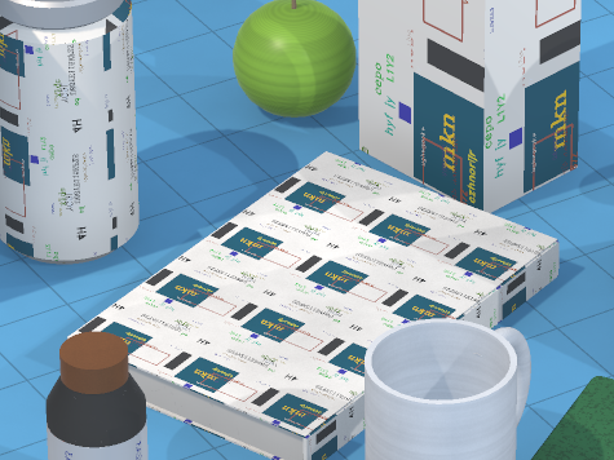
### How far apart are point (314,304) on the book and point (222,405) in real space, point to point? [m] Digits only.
0.09

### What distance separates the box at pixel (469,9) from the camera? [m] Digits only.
2.37

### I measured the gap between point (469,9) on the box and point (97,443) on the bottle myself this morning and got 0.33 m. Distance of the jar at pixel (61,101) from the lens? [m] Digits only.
2.35

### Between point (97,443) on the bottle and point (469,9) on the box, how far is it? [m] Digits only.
0.33

